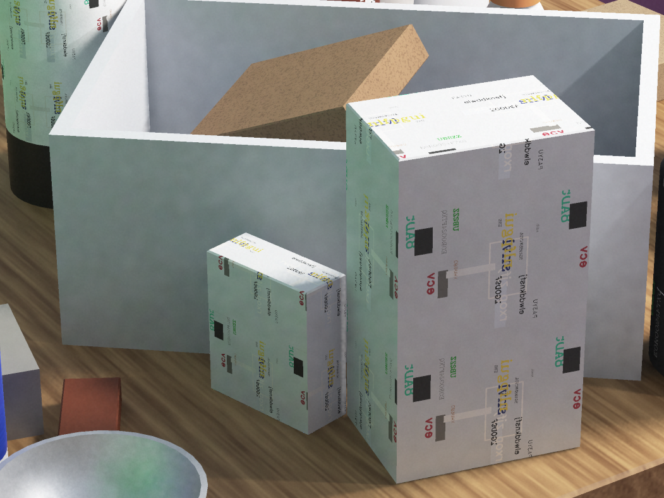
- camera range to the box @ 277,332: 117.1 centimeters
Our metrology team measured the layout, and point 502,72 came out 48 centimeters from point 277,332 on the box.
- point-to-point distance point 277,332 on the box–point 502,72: 48 centimeters
